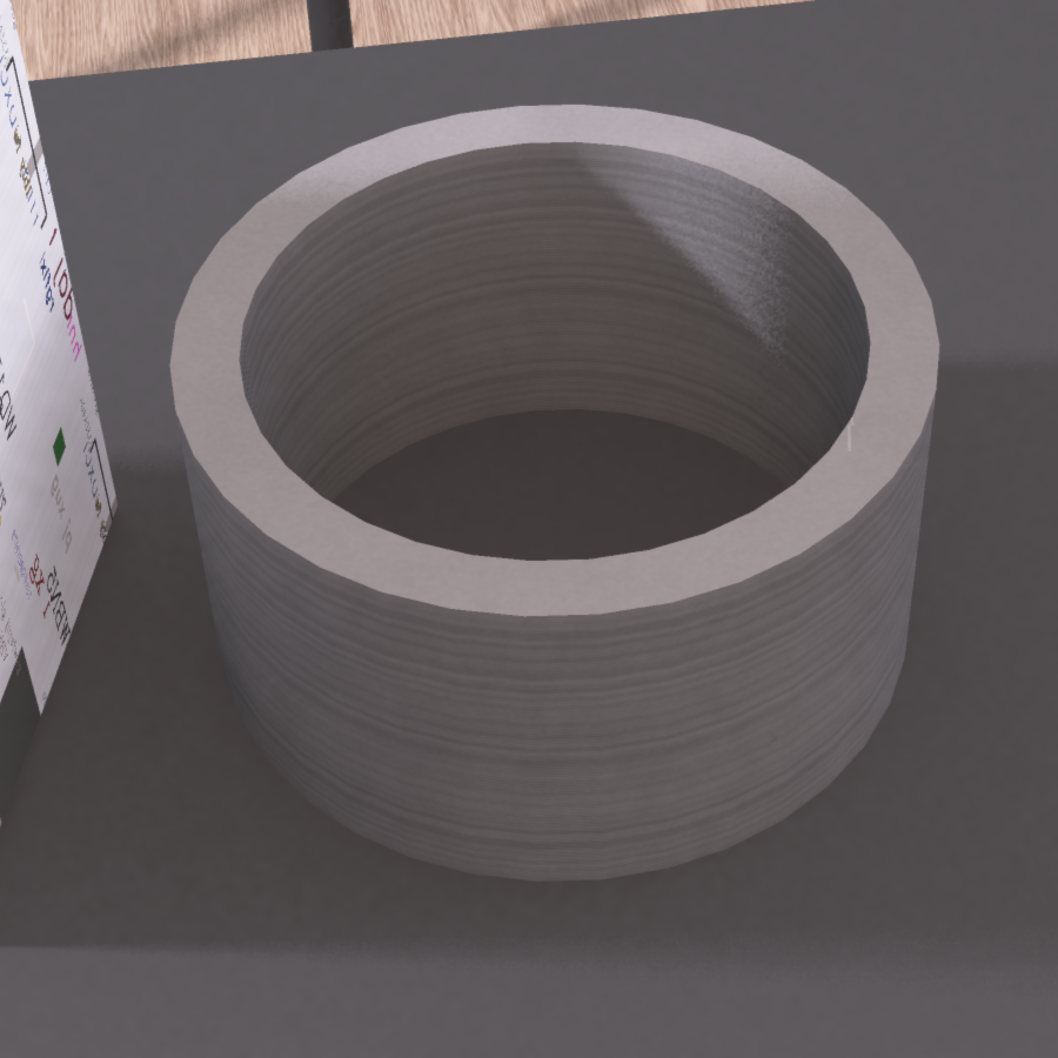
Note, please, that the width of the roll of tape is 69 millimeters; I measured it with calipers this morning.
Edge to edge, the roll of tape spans 69 millimeters.
